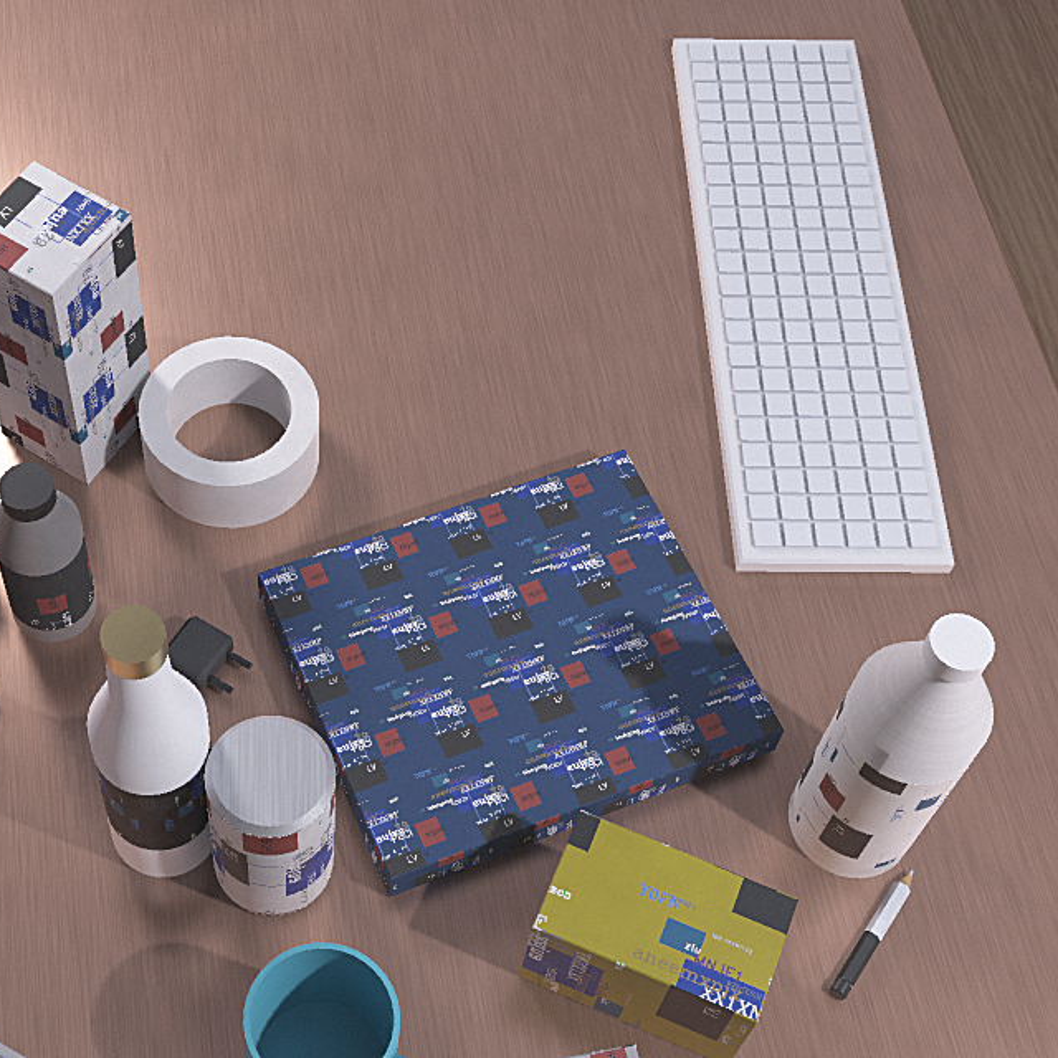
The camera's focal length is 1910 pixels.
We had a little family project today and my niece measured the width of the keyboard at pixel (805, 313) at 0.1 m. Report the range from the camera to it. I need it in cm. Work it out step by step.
True size = 10.0 cm (your figure)
Opposite edges: (706, 318), (901, 294)
Apparent size = √((901 - 706)² + (318 - 294)²) = 196 px
Distance from the camera = focal length · true size / apparent size = 1910 · 10.0 / 196 = 97.4 cm
